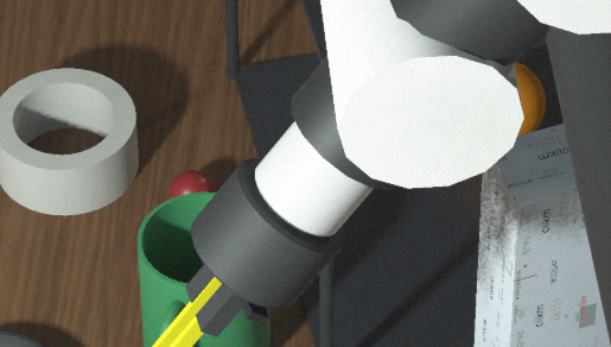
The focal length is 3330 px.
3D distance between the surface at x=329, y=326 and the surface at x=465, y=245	0.6 ft
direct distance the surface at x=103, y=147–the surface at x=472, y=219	0.9 ft
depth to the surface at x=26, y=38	8.5 ft
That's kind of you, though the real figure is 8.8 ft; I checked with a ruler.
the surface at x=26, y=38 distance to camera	8.8 ft
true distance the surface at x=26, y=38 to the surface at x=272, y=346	1.3 ft
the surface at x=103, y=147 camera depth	8.3 ft
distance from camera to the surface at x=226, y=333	7.8 ft
